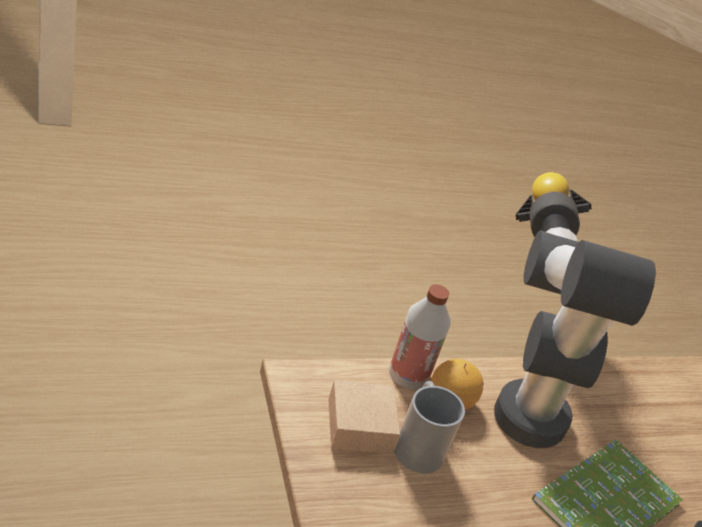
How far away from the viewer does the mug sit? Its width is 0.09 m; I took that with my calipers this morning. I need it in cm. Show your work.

Actual size = 9.0 cm (given)
Edges: (404, 418), (452, 439)
Size in pixels = √((452 - 404)² + (439 - 418)²) = 52 px
Focal length ≈ 1000 px
Depth = focal length × actual size / size in pixels = 1000 × 9.0 / 52 = 173.1 cm
